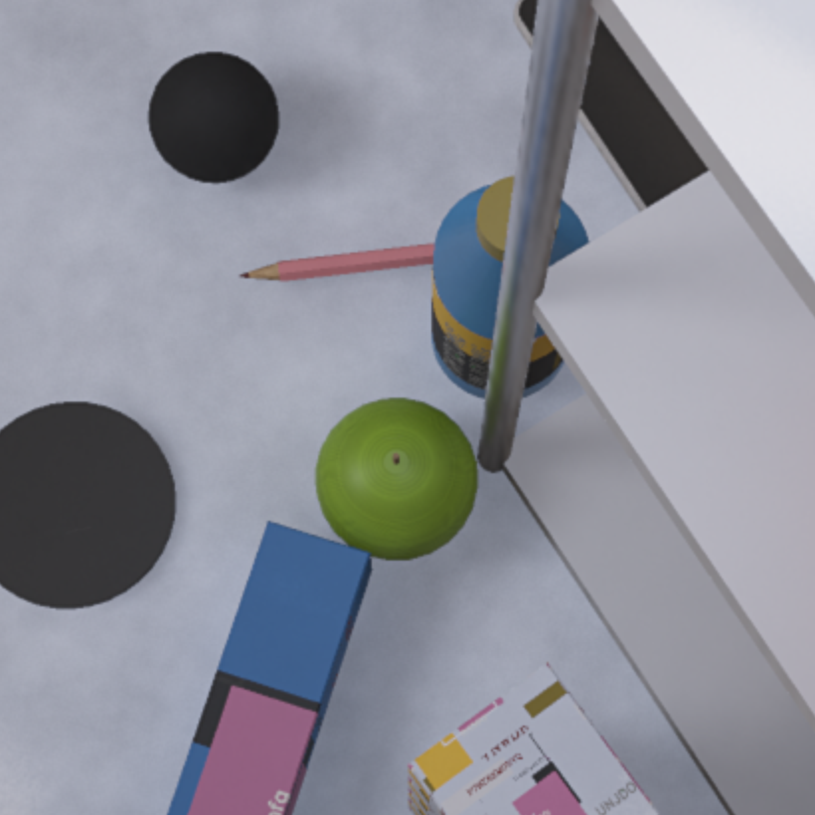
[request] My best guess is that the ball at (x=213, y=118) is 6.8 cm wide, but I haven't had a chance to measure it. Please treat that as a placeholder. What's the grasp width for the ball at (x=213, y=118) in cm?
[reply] 5.5
